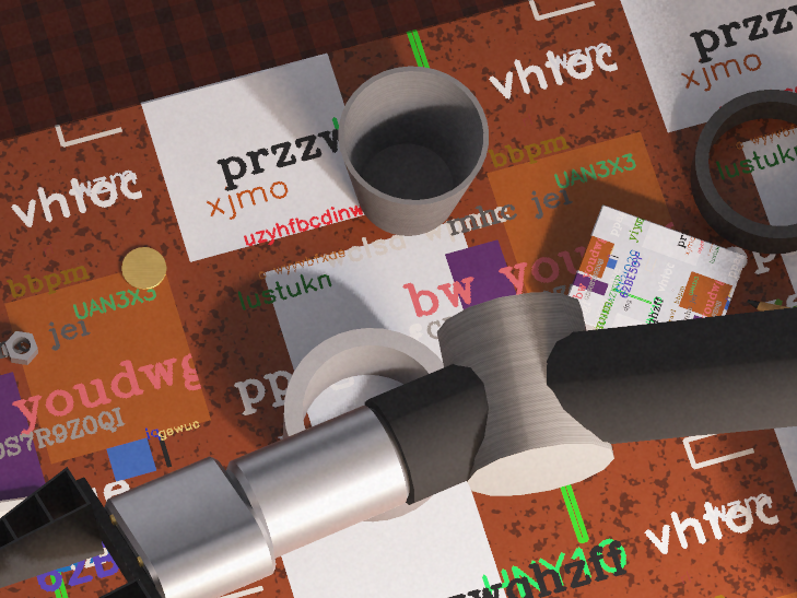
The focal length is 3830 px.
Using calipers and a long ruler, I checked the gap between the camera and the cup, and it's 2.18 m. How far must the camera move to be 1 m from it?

1.18 m.

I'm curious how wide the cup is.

0.09 m.

